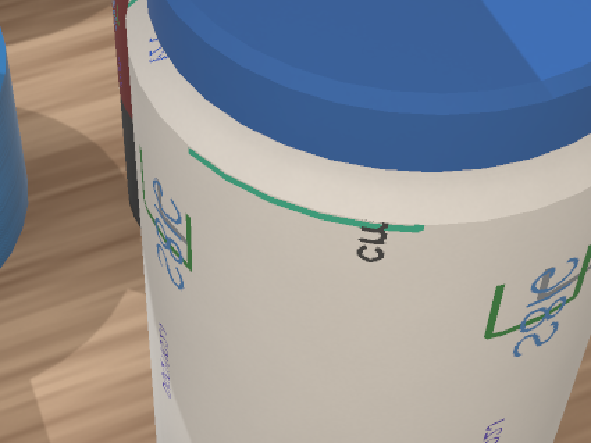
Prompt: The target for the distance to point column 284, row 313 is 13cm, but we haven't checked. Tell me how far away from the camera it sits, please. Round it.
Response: 21cm

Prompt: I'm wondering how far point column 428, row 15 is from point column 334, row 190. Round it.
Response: 3cm

